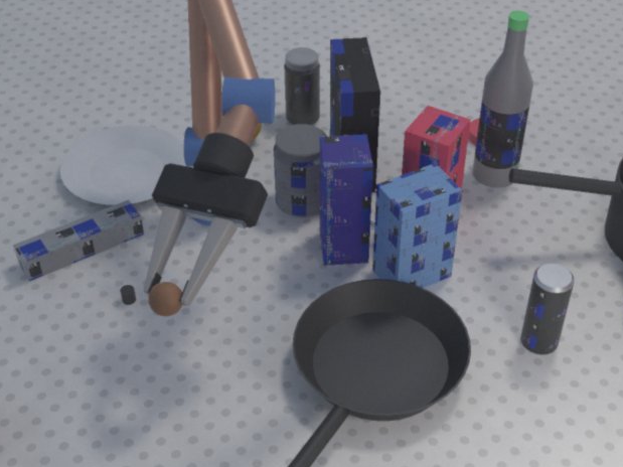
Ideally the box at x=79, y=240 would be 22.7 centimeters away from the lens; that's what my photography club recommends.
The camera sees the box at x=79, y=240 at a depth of 145.3 centimeters.
